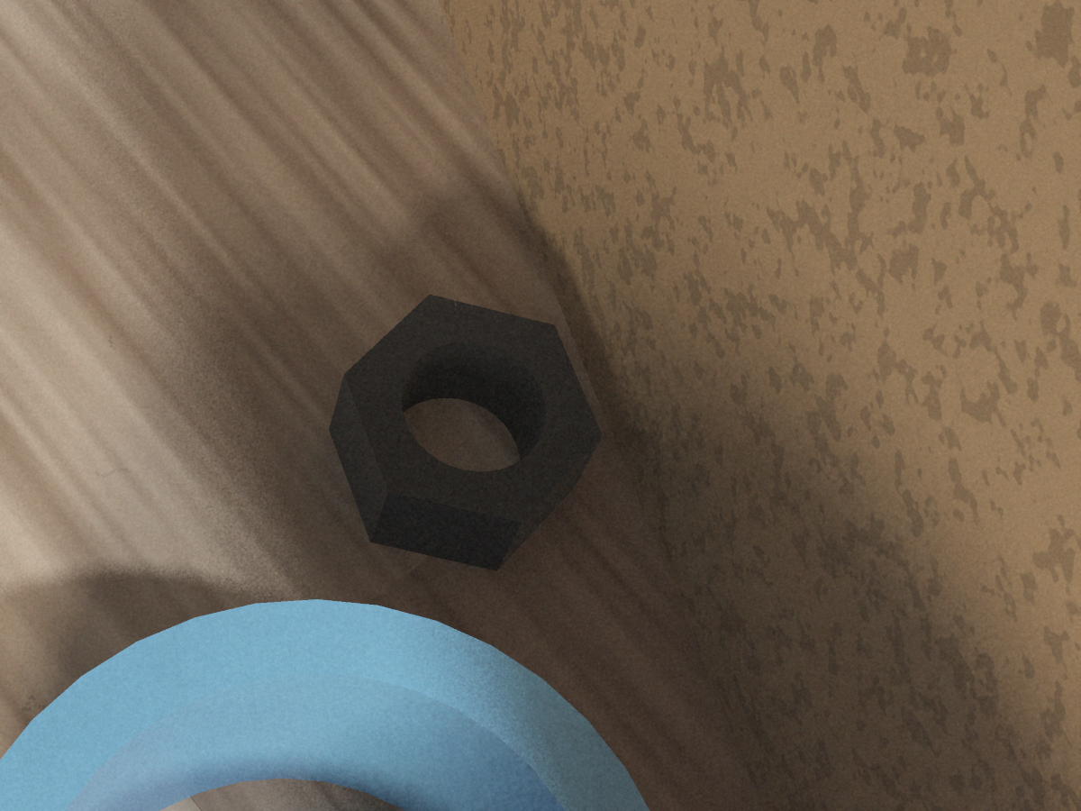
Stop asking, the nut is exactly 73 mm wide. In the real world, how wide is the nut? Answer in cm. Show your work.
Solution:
Actual size = 7.3 cm (from the question)
Answer: 7.3 cm
